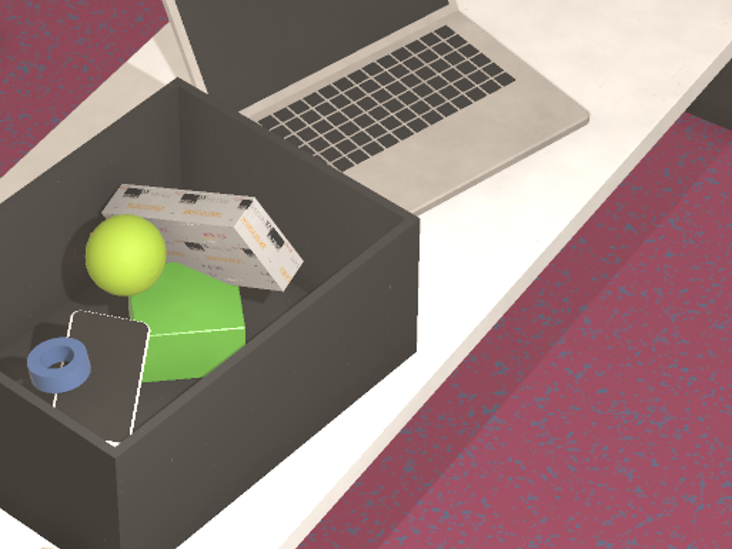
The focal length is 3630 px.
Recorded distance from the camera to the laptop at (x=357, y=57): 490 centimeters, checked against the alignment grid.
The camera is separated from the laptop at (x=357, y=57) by 490 centimeters.
